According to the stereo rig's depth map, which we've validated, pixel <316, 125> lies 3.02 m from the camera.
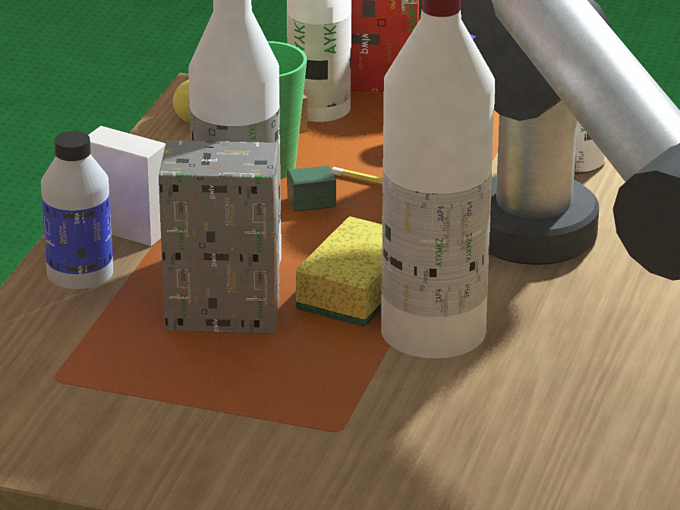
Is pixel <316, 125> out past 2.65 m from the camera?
Yep.
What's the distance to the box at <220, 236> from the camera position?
Around 2.55 m.
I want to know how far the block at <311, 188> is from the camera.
Around 2.82 m.
